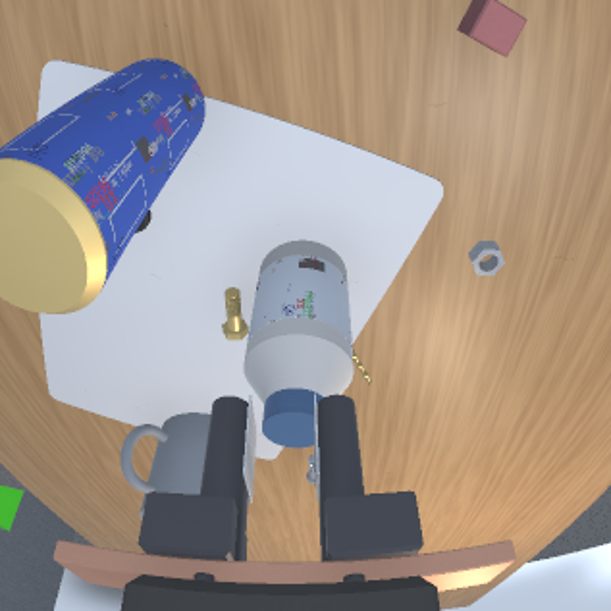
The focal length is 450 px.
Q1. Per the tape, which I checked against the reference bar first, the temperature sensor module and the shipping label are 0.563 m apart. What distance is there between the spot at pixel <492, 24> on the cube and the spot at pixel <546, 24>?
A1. Approx. 0.044 m.

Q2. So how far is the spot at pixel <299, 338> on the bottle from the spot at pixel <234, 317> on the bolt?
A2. Approx. 0.095 m.

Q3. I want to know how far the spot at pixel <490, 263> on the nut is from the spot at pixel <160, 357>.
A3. Approx. 0.248 m.

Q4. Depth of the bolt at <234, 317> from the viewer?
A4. Approx. 0.285 m.

